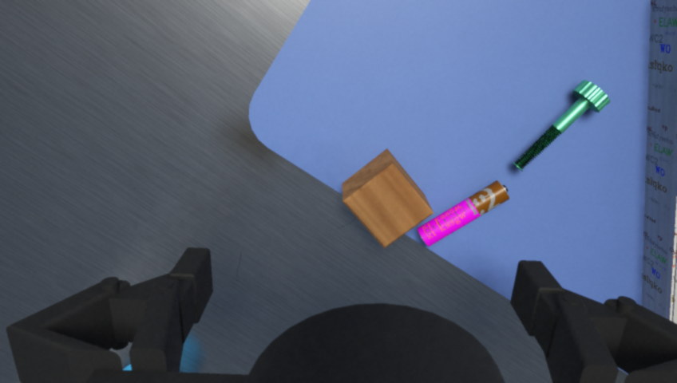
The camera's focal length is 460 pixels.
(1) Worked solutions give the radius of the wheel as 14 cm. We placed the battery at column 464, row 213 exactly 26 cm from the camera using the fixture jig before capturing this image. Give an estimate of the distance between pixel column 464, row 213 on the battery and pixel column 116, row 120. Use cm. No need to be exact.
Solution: 20 cm
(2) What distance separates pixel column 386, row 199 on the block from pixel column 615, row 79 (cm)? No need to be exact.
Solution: 14 cm
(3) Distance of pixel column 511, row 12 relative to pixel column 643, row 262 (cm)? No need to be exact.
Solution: 18 cm
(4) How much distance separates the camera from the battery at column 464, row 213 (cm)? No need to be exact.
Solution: 26 cm
